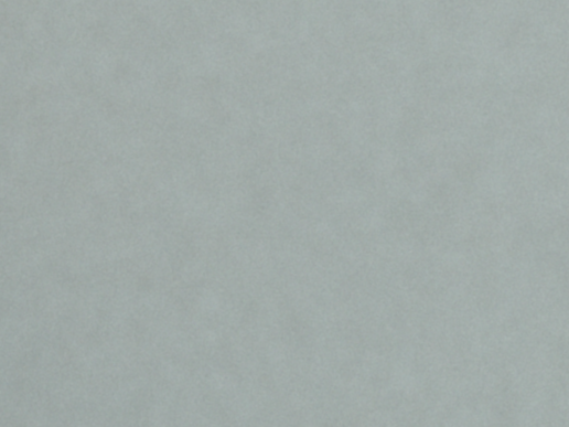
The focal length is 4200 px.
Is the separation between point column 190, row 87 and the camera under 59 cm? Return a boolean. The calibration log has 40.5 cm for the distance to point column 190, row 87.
True.

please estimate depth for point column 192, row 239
41.2 cm.

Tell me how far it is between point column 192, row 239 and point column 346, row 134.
2.3 cm.

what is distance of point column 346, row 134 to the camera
39.7 cm.

